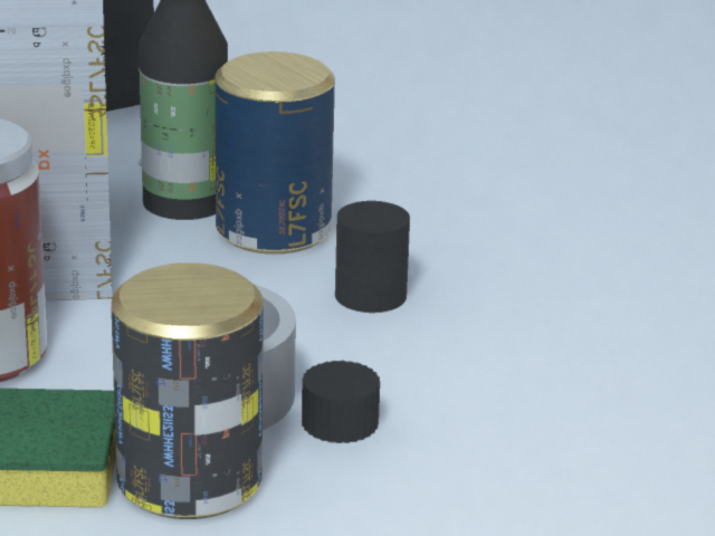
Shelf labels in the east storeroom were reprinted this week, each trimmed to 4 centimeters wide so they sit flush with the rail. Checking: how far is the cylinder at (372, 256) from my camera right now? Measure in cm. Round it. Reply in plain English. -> Maybe 118 centimeters.
